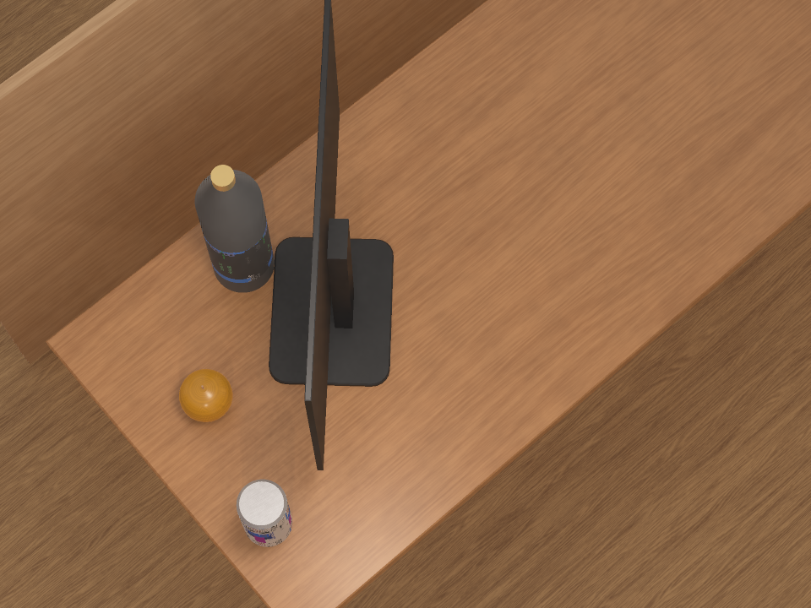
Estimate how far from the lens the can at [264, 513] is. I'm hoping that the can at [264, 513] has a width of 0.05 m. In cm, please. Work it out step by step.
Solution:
Actual size ≈ 6.4 cm
Edge pixels: (241, 520), (288, 505)
Size in the image = sqrt((288 - 241)^2 + (520 - 505)^2) = 49 px
Focal length ≈ 1690 px
Distance = focal length * actual size / size in the image = 1690 * 6.4 / 49 = 220.7 cm
